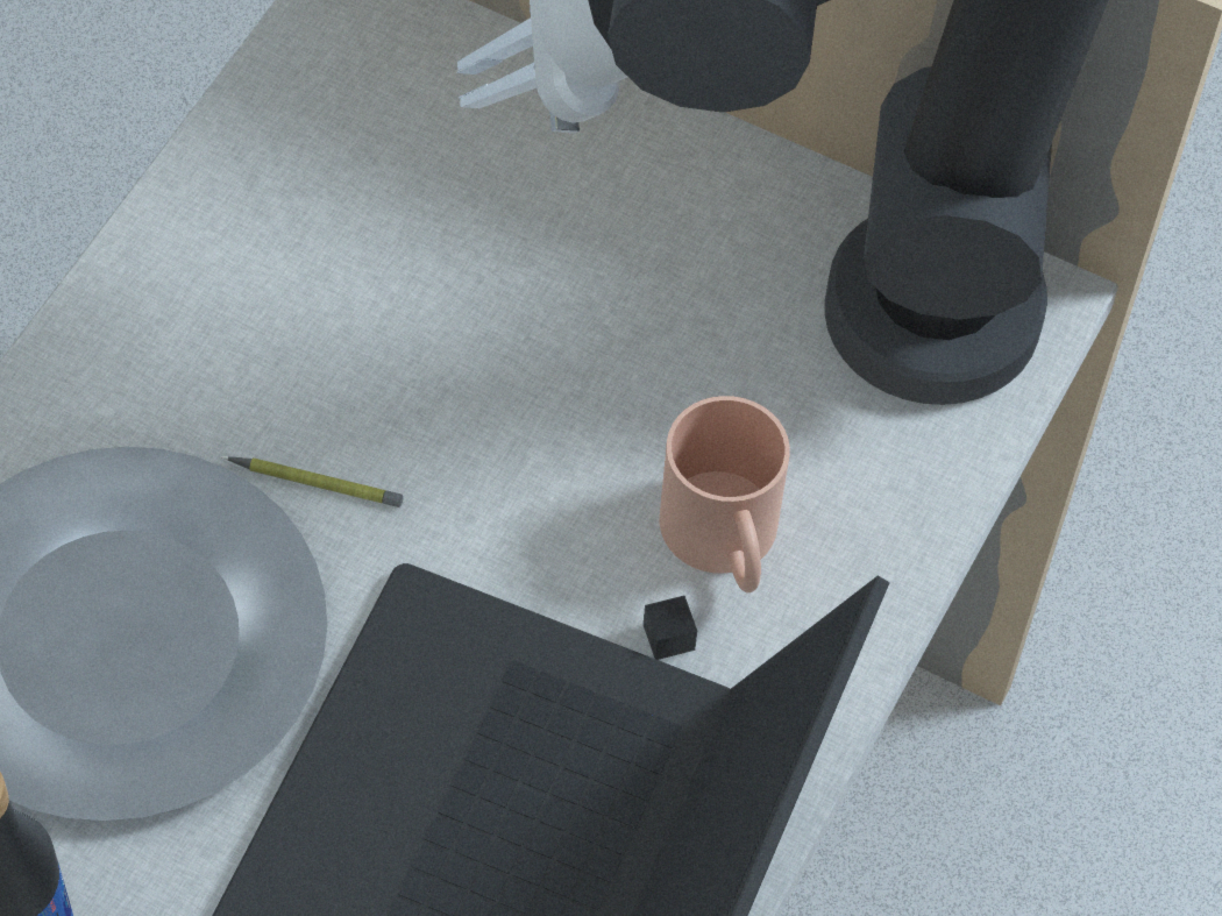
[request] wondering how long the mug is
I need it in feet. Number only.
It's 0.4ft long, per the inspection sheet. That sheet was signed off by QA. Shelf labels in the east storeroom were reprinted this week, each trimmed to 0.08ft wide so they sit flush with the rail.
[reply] 0.4
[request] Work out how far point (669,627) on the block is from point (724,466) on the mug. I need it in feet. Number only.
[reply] 0.5
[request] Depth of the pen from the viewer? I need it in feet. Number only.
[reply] 7.1
